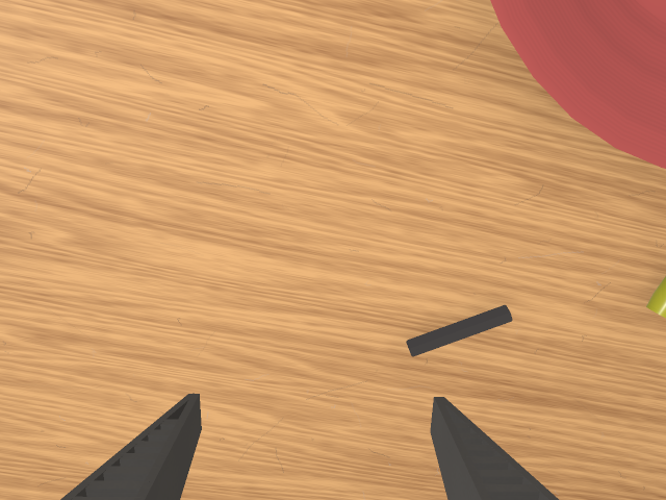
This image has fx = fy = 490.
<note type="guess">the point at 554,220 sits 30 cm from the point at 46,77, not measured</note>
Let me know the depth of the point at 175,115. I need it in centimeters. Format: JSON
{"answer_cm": 17.1}
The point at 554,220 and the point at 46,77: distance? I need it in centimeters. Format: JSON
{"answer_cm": 18.9}
